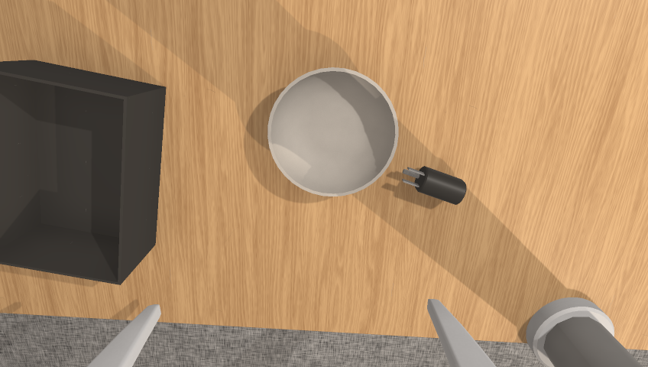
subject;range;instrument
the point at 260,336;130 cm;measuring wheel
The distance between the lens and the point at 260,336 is 130 cm.
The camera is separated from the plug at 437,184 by 36 cm.
